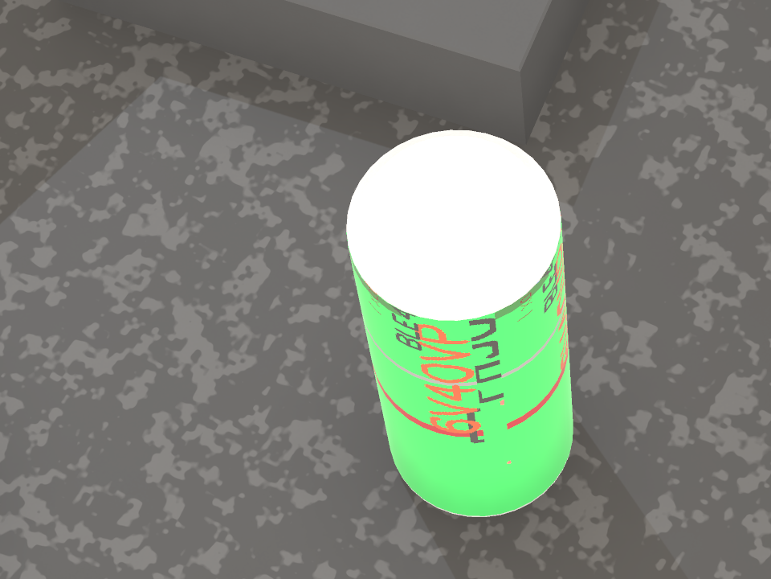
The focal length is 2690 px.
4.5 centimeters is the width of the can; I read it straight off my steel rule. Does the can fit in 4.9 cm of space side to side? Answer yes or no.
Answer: Yes.
